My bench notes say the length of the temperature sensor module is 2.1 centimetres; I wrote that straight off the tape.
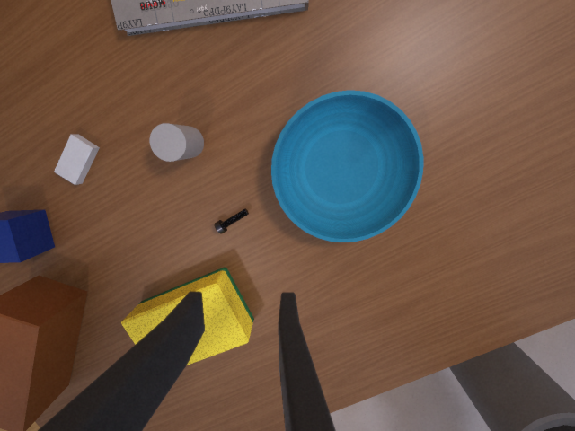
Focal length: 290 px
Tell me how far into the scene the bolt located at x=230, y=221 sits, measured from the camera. 24.6 centimetres
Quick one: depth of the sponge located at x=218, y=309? 23.8 centimetres
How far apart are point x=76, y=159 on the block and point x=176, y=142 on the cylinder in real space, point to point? 10.2 centimetres
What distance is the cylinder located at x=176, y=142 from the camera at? 20 centimetres
